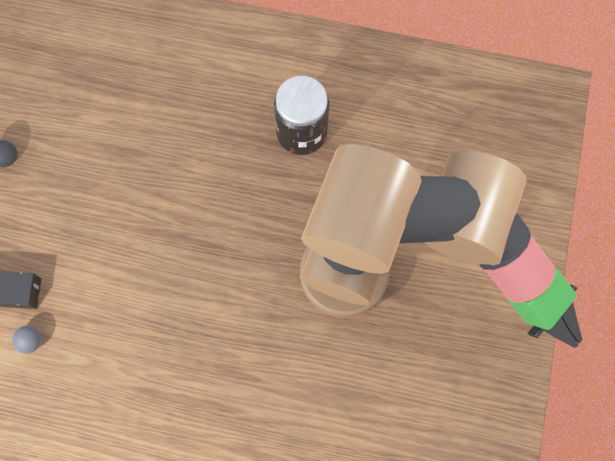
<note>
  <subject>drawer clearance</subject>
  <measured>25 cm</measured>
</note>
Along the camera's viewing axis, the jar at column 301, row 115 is 118 cm out.
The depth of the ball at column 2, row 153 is 126 cm.
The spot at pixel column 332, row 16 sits 238 cm from the camera.
